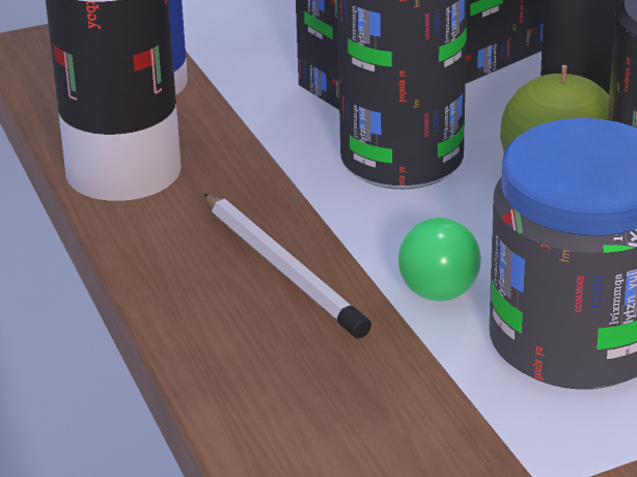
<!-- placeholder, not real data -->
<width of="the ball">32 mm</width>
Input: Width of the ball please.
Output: 39 mm
